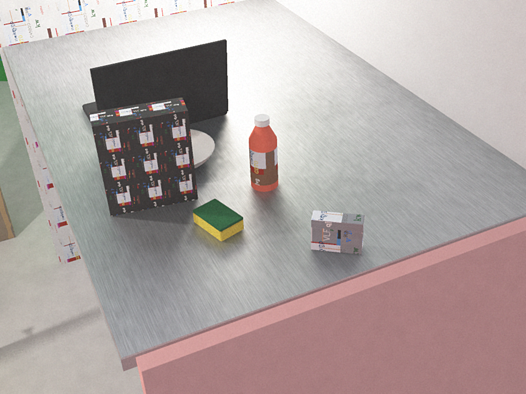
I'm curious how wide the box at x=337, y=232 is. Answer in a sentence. I'd put it at 9 centimetres.
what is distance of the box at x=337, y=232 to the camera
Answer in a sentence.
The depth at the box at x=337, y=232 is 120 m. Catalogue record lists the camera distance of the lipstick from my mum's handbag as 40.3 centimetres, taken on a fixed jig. It looks closer to 117.8 centimetres, so I'd double-check that 120 m.
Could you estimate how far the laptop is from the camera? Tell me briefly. 150.5 centimetres.
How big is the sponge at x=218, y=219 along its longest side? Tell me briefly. Around 9.1 centimetres, longest side.
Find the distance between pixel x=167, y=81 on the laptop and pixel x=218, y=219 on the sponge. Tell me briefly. 41.7 centimetres
